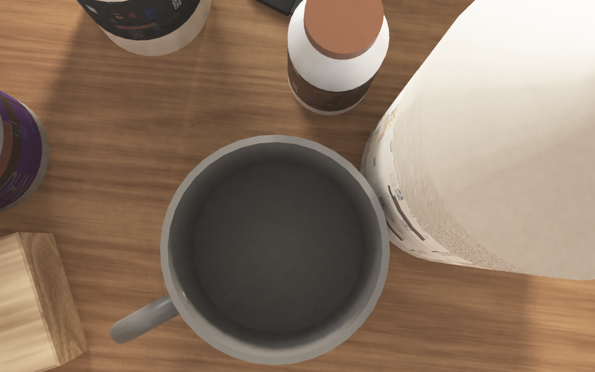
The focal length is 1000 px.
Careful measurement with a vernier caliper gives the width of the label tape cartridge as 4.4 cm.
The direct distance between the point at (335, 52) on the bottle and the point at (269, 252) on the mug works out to 15.3 cm.
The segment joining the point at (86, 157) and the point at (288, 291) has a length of 12.2 cm.
